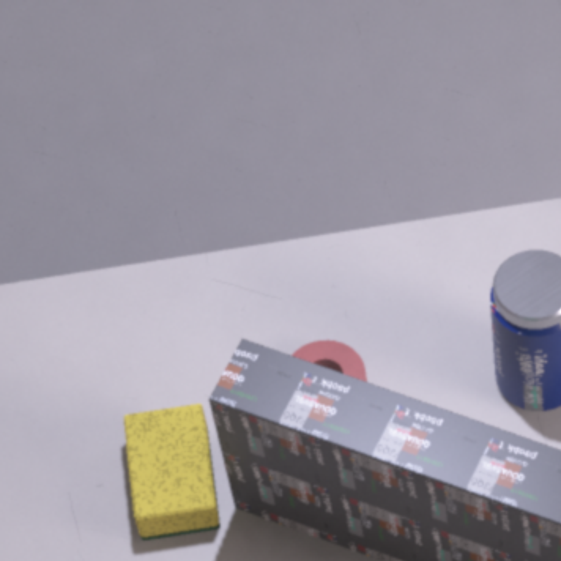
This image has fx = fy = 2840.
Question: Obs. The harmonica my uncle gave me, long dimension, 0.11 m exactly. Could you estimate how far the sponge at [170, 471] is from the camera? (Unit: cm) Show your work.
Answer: Real span ≈ 10.8 cm
Endpoints: (162, 408), (179, 534)
Span in the image = √((179 − 162)² + (534 − 408)²) = 127 px
Depth = focal length × real span ÷ span in the image = 2840 × 10.8 ÷ 127 = 241.5 cm
